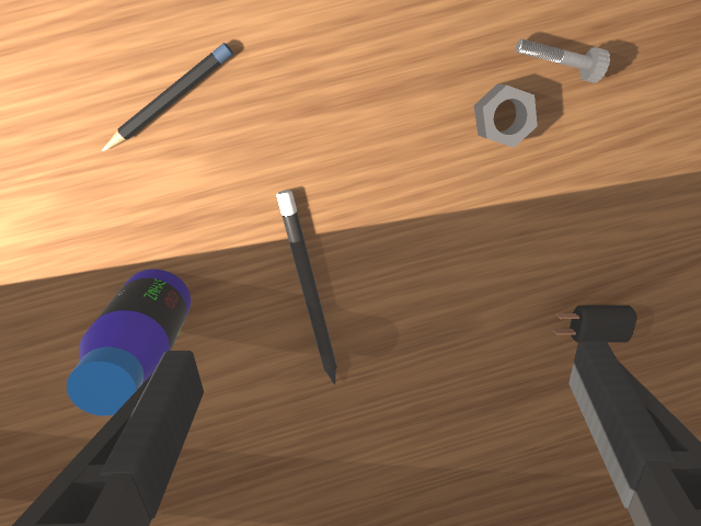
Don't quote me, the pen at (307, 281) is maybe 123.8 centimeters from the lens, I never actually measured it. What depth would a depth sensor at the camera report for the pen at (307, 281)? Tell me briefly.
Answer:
About 33.3 centimeters.
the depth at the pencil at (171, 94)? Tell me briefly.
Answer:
Its depth is about 28.9 centimeters.
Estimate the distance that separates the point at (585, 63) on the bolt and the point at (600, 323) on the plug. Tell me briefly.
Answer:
Somewhere around 17.8 centimeters.
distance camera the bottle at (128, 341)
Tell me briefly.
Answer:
26 centimeters or so.
